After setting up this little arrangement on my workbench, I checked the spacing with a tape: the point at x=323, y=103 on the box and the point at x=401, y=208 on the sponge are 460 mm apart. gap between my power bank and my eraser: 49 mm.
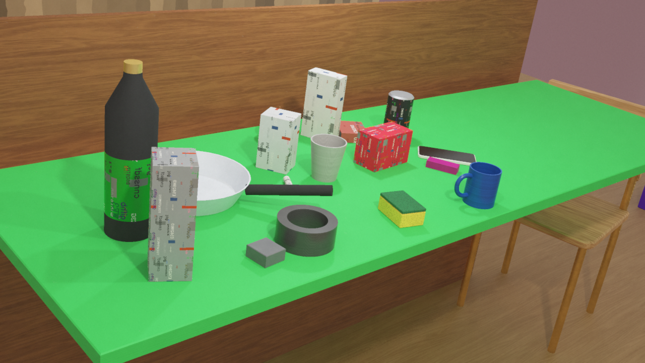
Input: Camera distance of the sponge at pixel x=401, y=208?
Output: 1486 mm.
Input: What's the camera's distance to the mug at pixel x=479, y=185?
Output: 1605 mm.
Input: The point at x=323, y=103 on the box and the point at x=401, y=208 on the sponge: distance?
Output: 460 mm.
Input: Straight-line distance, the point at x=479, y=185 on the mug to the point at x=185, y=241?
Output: 703 mm.
